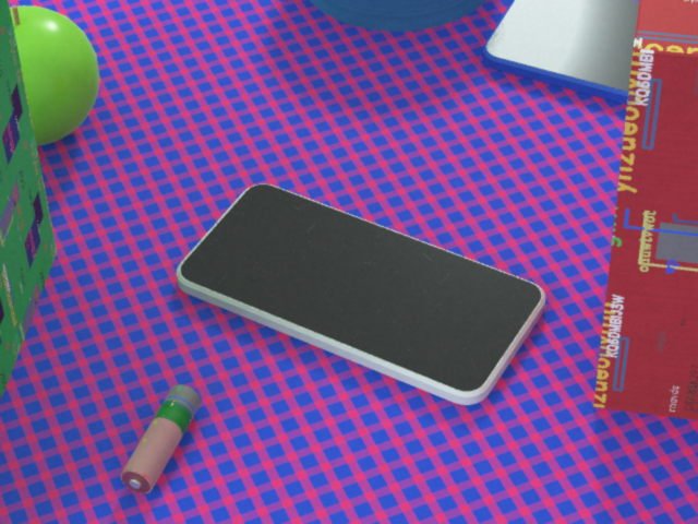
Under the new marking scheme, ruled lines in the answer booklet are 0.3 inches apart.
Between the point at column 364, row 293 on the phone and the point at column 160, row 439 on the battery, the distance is 4.8 inches.
